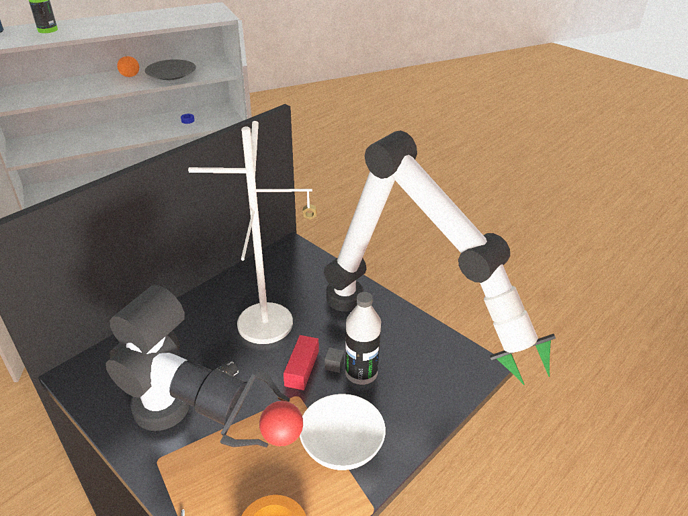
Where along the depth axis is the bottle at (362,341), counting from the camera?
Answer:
116.7 cm
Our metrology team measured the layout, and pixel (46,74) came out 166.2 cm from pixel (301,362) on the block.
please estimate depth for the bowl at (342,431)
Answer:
115.1 cm
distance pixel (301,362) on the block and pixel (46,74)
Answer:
166.2 cm
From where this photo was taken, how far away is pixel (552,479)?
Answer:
189.3 cm
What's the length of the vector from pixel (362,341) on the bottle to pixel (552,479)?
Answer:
109.2 cm
